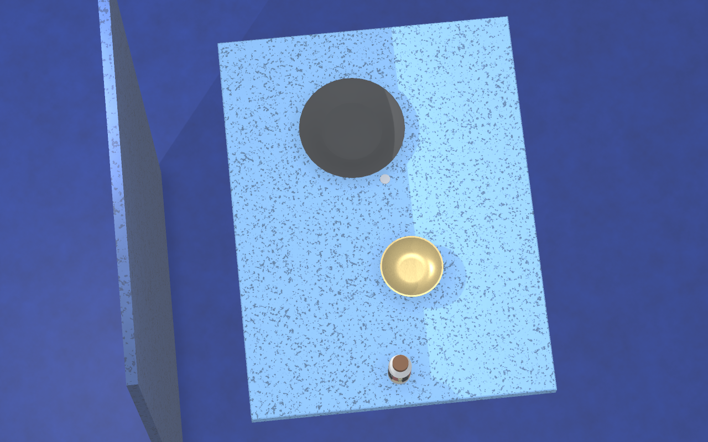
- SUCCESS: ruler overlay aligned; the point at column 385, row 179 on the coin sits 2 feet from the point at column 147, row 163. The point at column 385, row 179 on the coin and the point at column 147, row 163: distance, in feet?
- 2 feet
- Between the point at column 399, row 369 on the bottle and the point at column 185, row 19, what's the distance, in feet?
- roughly 5 feet
